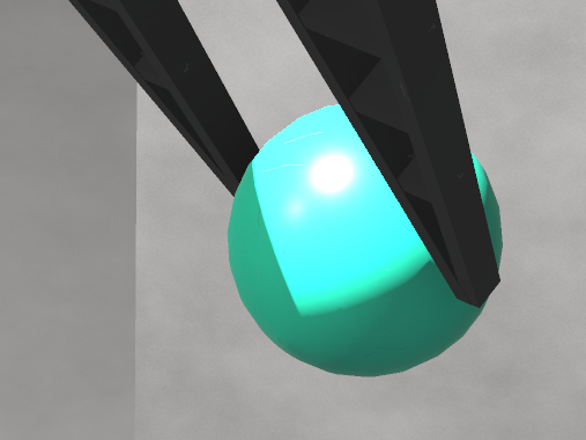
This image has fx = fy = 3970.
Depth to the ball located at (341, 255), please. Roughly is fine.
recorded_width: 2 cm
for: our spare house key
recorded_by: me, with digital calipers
56 cm

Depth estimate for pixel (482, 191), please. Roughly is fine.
57 cm

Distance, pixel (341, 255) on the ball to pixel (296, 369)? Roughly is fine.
112 cm

